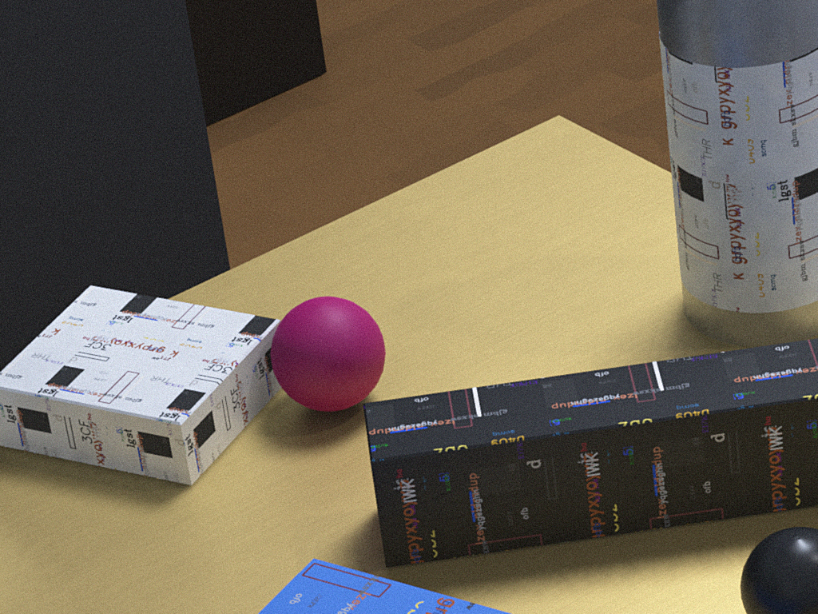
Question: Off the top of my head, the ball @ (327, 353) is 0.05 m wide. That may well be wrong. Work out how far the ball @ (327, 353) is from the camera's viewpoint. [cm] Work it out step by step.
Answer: Physical size ≈ 4.2 cm
Opposite edges: (272, 345), (384, 361)
Apparent size = sqrt((384 - 272)^2 + (361 - 345)^2) = 113 px
Focal length ≈ 3430 px
Distance = focal length * physical size / apparent size = 3430 * 4.2 / 113 = 127.5 cm
